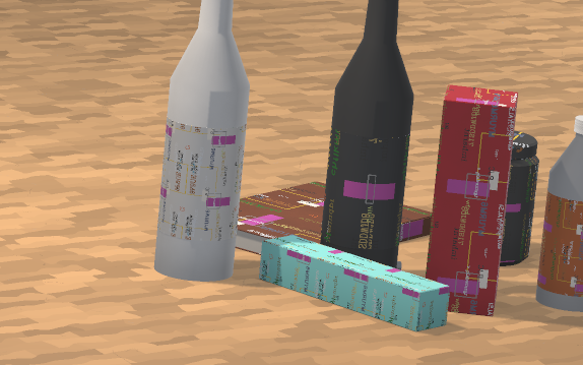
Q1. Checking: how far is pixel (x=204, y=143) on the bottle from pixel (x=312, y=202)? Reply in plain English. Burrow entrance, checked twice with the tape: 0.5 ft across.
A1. Around 1 ft, point to point.

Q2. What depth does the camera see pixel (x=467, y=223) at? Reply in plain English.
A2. Pixel (x=467, y=223) sits about 12.1 ft away.

